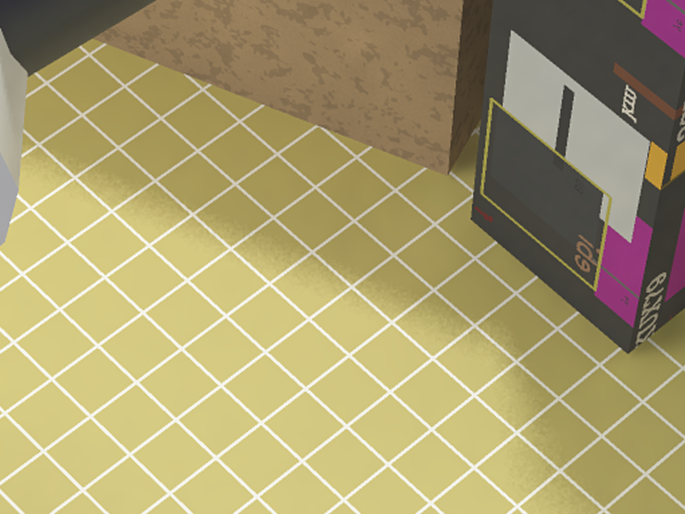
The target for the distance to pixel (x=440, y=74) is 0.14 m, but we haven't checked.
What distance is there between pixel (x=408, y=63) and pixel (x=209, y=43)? 0.066 m.
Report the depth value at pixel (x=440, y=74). 0.722 m.
